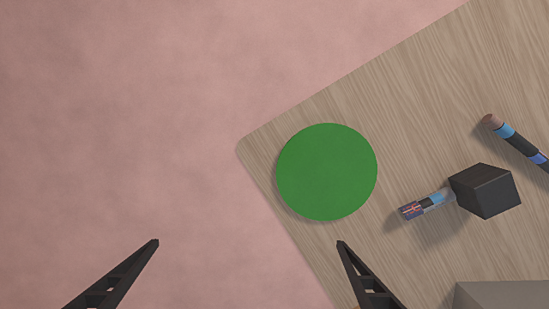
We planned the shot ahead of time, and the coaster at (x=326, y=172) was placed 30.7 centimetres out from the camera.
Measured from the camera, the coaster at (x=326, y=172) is 30.7 centimetres away.
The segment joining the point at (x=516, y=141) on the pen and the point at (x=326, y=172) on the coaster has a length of 22.8 centimetres.
